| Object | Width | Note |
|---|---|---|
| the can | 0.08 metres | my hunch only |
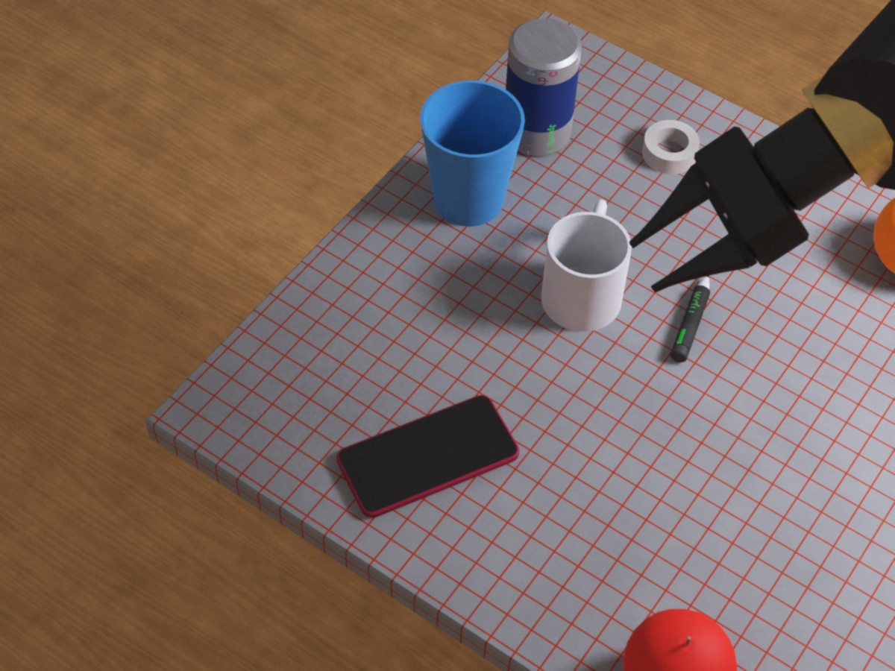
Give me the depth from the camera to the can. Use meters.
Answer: 1.41 metres.
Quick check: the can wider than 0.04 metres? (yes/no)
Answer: Yes.
